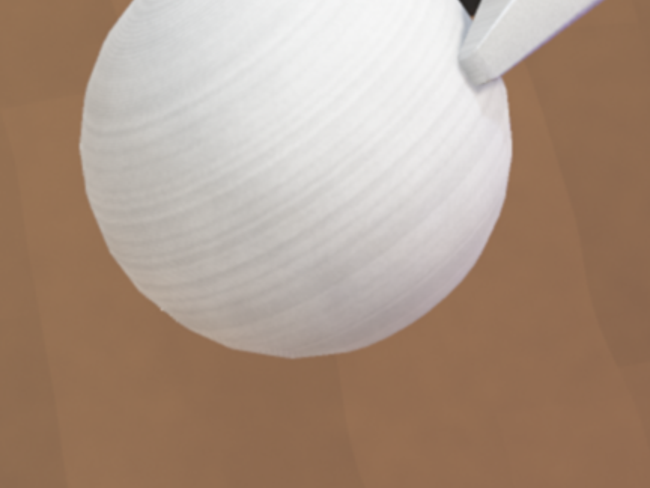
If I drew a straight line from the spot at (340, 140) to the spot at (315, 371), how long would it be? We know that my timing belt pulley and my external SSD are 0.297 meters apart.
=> Around 1.095 meters
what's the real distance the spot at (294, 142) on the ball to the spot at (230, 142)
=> Around 0.009 meters
